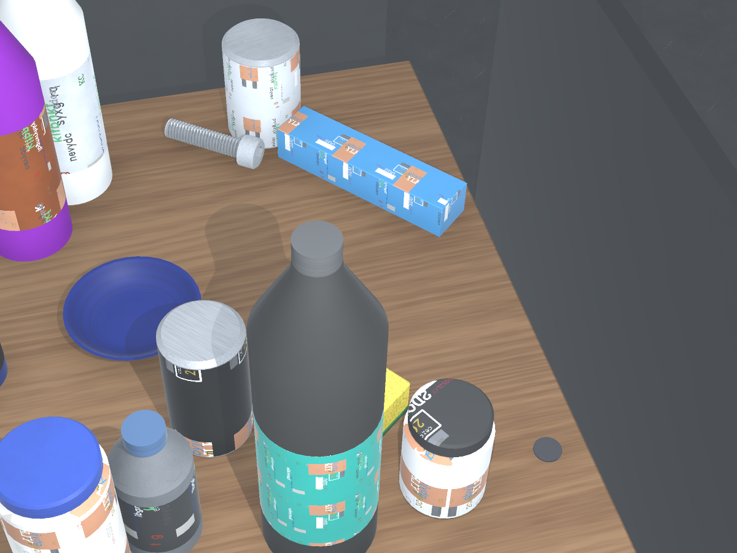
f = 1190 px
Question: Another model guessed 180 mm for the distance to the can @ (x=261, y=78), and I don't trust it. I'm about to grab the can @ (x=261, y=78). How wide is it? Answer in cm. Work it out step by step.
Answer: Depth ≈ 114.3 cm
Endpoints: (224, 84), (299, 82)
Apparent size = √((299 - 224)² + (84 - 82)²) = 75 px
Real size = depth × apparent size / focal length = 114.3 × 75 / 1190 = 7.2 cm
